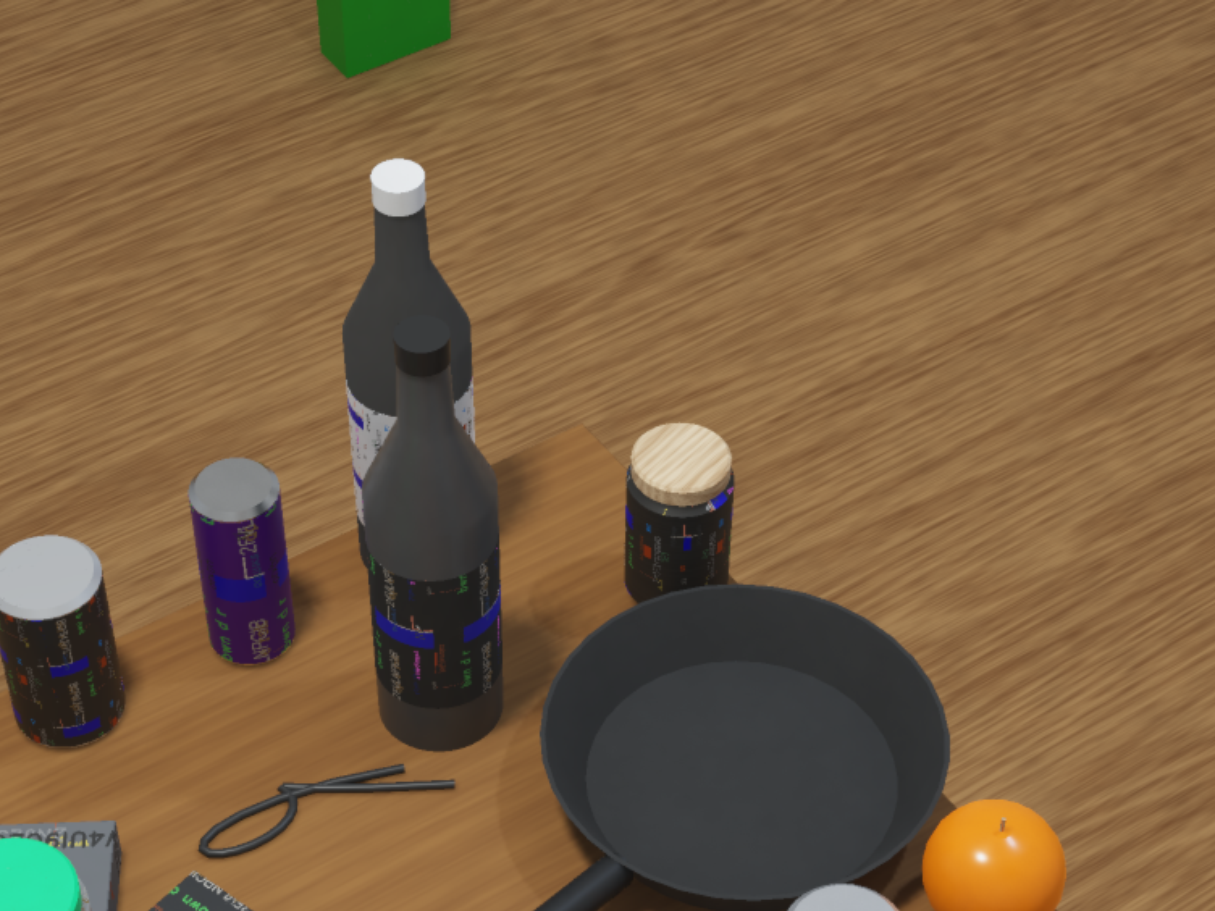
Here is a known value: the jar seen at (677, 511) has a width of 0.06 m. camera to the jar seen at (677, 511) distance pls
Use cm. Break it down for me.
True span ~ 6.0 cm (given)
Endpoints: (625, 512), (730, 515)
Span in pixels = sqrt((730 - 625)**2 + (515 - 512)**2) = 105 px
Focal length ~ 2730 px
Depth = focal length * true span / span in pixels = 2730 * 6.0 / 105 = 156.0 cm
